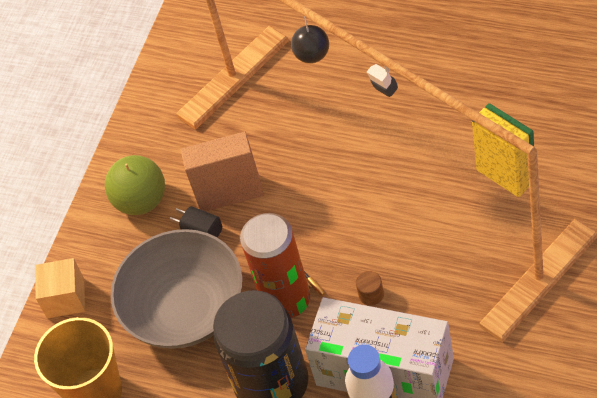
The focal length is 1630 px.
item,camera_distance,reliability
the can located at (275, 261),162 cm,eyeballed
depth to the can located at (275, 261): 163 cm
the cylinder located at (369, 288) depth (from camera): 170 cm
